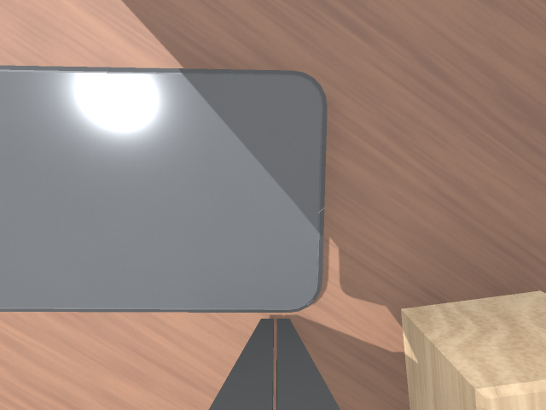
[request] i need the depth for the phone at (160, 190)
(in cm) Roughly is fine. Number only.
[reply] 10
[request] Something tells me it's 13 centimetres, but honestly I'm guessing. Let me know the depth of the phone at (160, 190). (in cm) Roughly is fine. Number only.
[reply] 10
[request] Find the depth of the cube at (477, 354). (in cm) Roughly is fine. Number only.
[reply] 9
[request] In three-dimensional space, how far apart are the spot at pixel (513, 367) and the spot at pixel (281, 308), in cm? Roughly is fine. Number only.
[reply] 6
